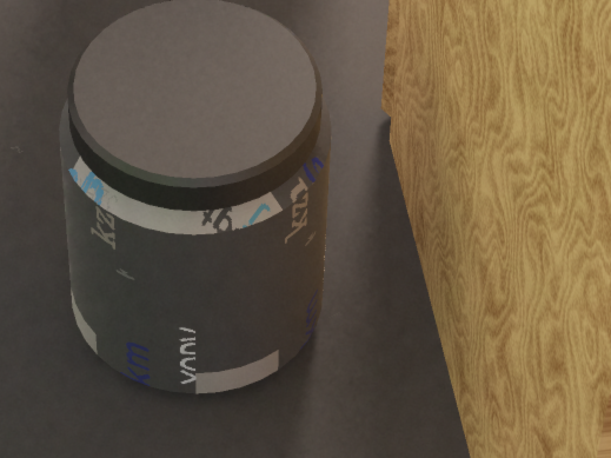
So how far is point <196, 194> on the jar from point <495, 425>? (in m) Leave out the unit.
0.117
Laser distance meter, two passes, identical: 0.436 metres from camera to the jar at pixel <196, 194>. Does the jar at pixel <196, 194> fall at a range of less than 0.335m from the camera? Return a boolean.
False
